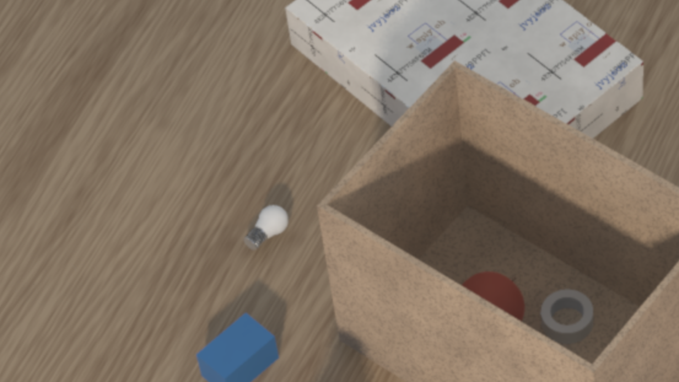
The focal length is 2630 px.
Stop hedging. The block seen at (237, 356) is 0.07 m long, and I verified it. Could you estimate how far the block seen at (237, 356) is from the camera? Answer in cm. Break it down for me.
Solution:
Physical size = 7.0 cm (from the question)
Edge pixels: (207, 381), (267, 330)
Apparent size = sqrt((267 - 207)^2 + (381 - 330)^2) = 79 px
Distance from the camera = focal length * physical size / apparent size = 2630 * 7.0 / 79 = 233.0 cm
